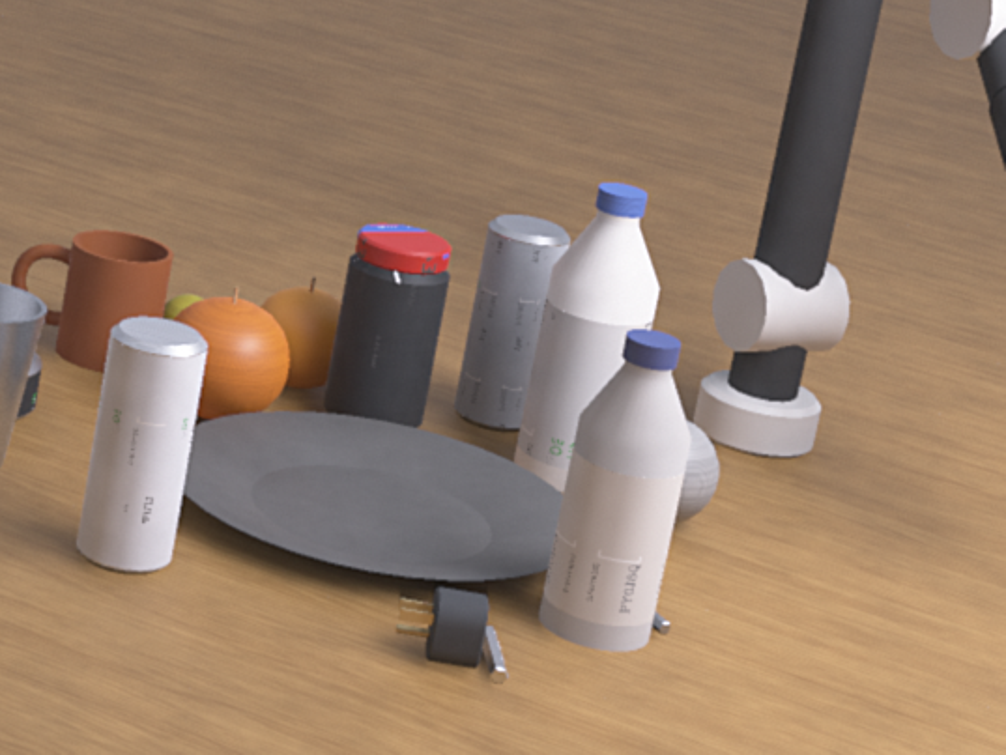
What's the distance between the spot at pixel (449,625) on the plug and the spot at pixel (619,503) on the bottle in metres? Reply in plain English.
The 3D distance between the spot at pixel (449,625) on the plug and the spot at pixel (619,503) on the bottle comes to 0.12 metres.

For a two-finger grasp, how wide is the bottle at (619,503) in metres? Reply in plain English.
The physical width of the bottle at (619,503) comes out to 0.06 metres.

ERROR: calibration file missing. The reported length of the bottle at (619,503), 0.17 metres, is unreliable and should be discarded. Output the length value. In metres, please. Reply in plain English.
The span of the bottle at (619,503) along its longest direction is 0.18 metres.

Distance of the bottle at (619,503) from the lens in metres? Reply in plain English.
The bottle at (619,503) has a depth from the camera of 1.75 metres.

